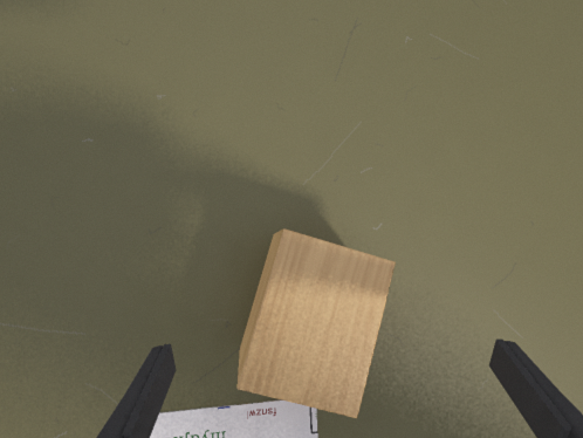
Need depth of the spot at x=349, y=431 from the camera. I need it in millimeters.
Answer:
162
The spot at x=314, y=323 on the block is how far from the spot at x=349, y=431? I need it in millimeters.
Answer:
81
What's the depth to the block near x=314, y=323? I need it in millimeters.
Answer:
117
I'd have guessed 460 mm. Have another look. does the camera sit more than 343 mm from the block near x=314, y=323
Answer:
no
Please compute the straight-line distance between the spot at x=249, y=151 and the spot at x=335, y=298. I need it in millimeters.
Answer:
85
